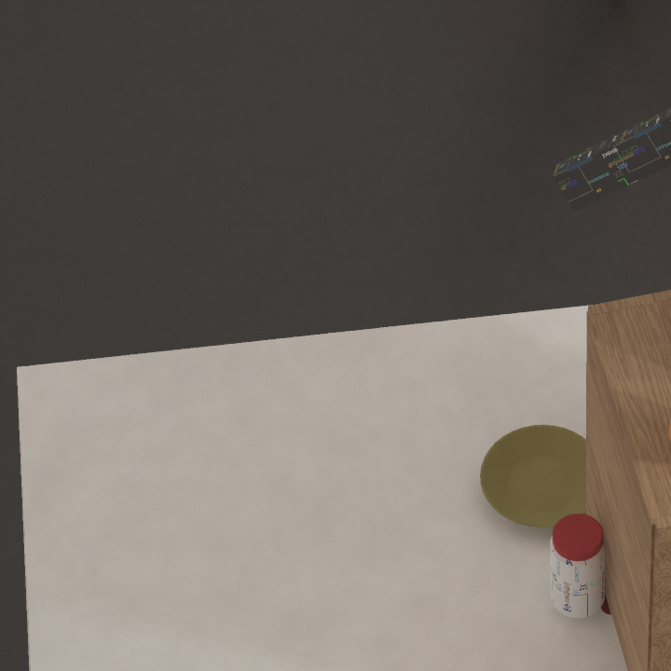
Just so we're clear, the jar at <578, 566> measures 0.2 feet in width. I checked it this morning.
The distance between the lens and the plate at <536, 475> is 13.1 feet.
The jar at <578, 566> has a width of 0.2 feet.
